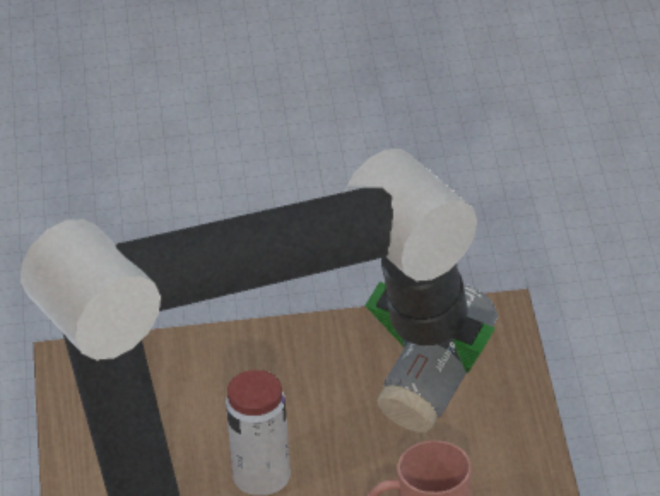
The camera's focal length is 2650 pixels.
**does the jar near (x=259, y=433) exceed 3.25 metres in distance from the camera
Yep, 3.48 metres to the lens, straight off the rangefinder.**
Yes

